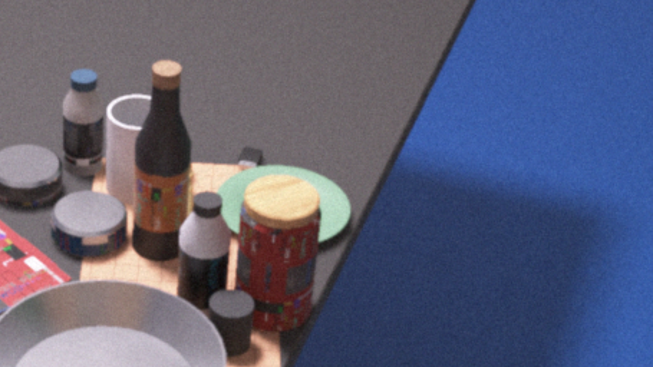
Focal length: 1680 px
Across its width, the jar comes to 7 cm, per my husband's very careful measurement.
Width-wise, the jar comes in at 7 cm.
